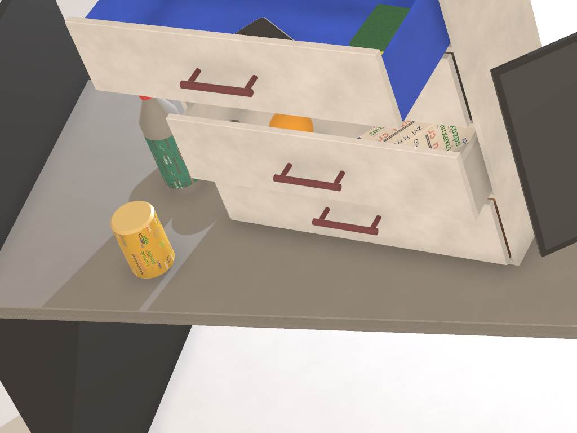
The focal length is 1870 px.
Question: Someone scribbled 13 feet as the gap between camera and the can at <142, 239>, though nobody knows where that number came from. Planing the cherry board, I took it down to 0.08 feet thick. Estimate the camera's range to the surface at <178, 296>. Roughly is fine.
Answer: It's roughly 10 feet from the lens.

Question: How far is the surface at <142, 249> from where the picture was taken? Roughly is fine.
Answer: I'd say 10 feet.

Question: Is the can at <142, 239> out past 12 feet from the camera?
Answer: No.

